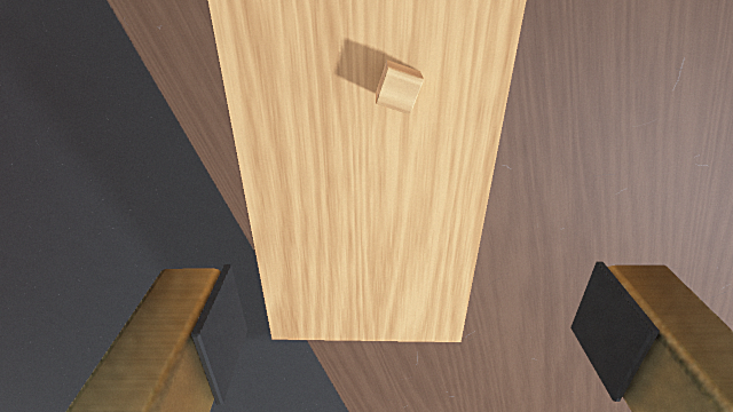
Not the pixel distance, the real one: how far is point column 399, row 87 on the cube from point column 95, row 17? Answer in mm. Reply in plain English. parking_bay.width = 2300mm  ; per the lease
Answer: In the real scene, point column 399, row 87 on the cube and point column 95, row 17 are separated by 1206mm, point to point.
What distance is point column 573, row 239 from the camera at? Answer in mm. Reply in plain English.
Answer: Seen from the camera, point column 573, row 239 lies at a depth of 366mm.
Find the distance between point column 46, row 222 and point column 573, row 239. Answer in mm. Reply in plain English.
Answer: A straight line from point column 46, row 222 to point column 573, row 239 would be 1765mm long.
